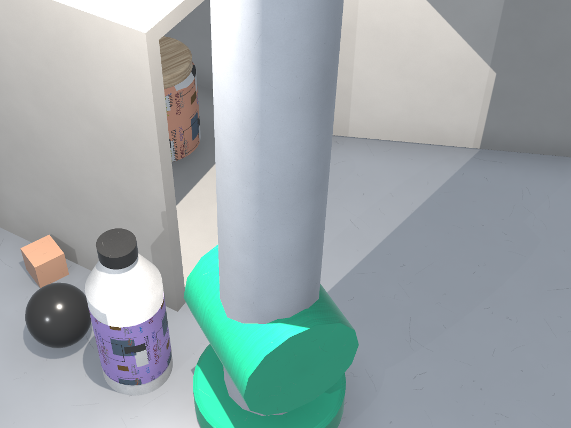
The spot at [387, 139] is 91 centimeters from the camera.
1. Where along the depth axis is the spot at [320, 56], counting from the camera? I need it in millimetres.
450
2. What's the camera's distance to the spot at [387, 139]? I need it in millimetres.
910
